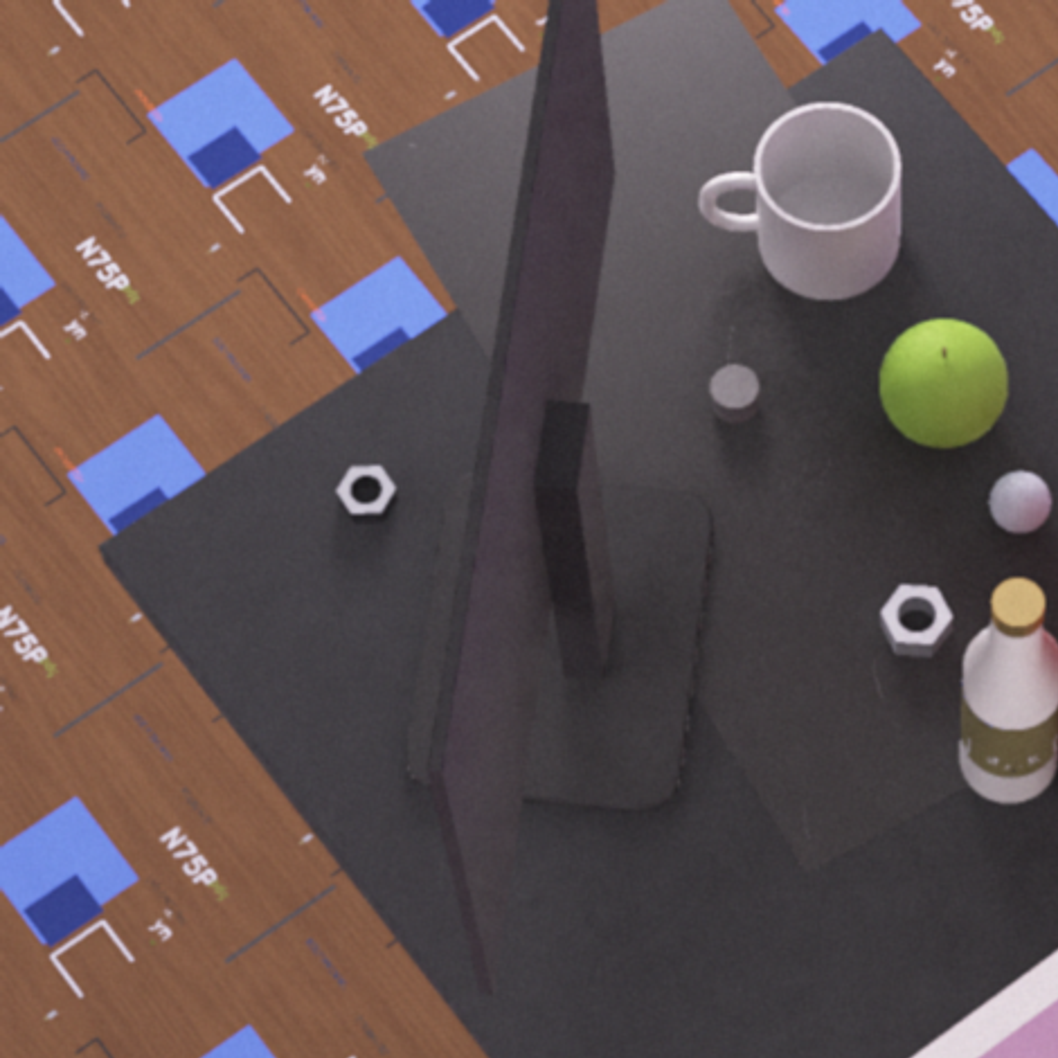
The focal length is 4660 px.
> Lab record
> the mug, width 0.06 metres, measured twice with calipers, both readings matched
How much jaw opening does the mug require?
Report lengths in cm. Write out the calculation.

Actual size ≈ 6.0 cm (given)
There's nothing to calculate: the width is 6.0 cm.
